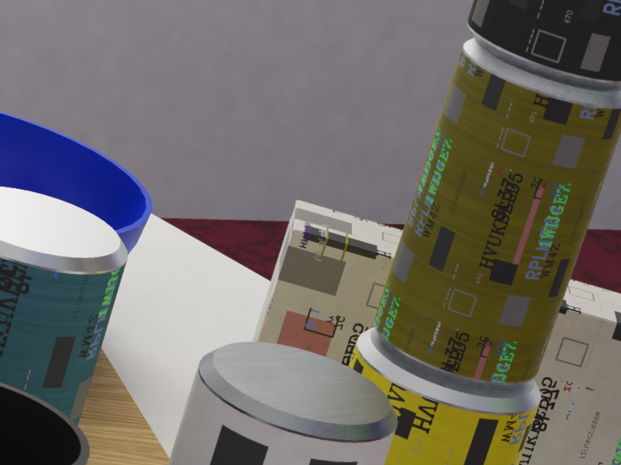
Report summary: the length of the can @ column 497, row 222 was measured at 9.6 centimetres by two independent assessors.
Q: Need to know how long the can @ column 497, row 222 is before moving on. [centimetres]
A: 9.6 centimetres
